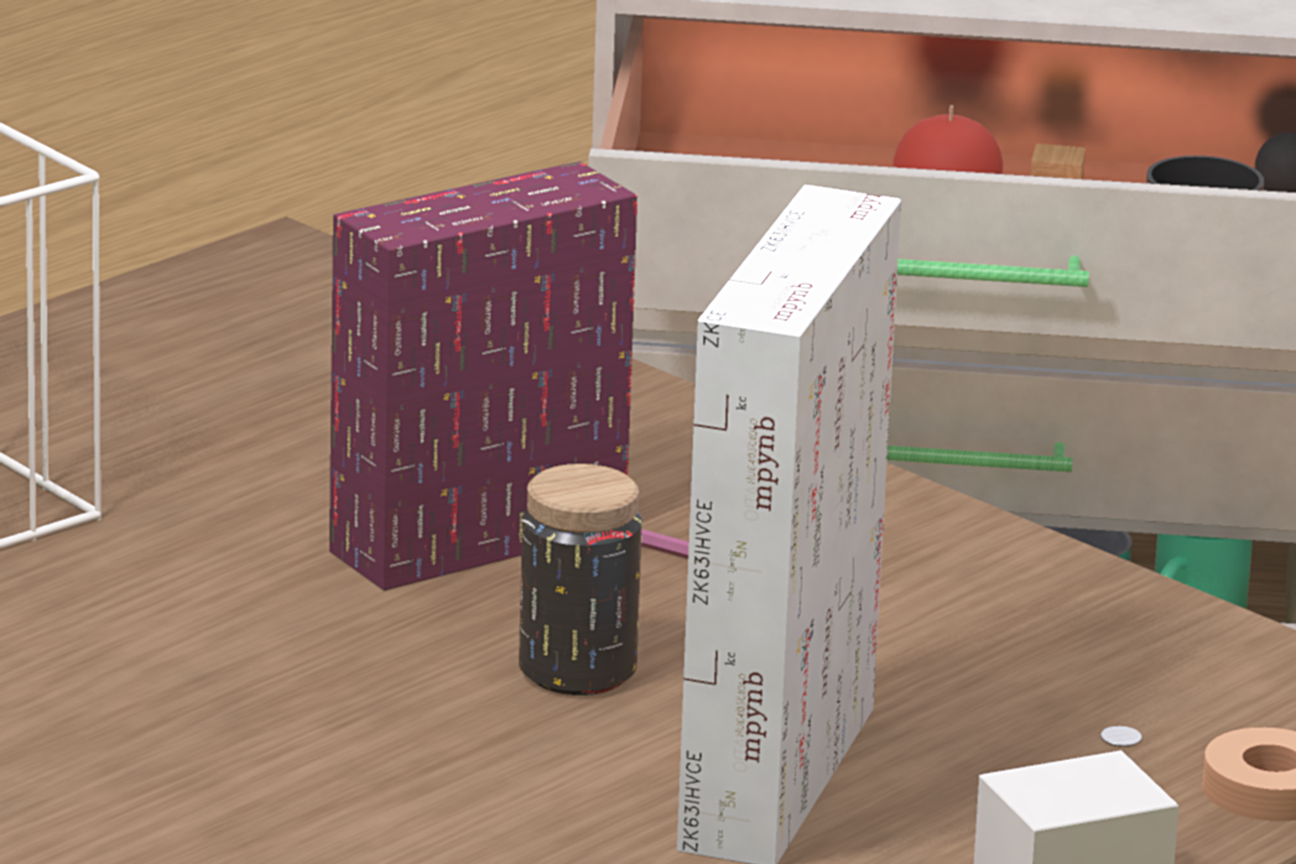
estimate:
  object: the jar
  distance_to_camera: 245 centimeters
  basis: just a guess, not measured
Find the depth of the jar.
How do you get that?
True size ≈ 6.3 cm
Edge pixels: (521, 577), (639, 582)
Size in the image = √((639 - 521)² + (582 - 577)²) = 118 px
Focal length ≈ 5950 px
Depth = focal length × true size / size in the image = 5950 × 6.3 / 118 = 317.7 cm
